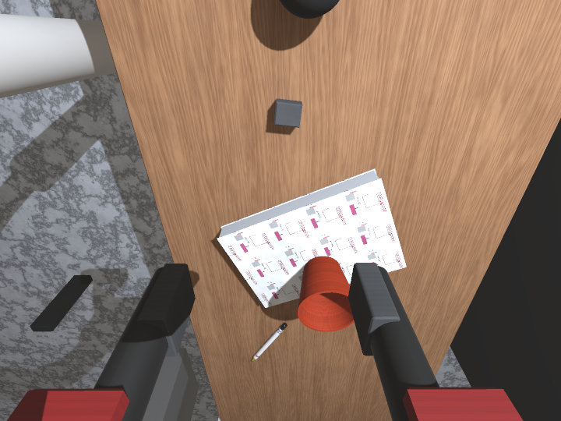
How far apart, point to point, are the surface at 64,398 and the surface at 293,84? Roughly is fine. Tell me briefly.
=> ~32 centimeters
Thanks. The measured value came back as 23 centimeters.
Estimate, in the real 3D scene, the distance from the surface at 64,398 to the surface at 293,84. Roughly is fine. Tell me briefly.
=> From what you told me, 23 centimeters.
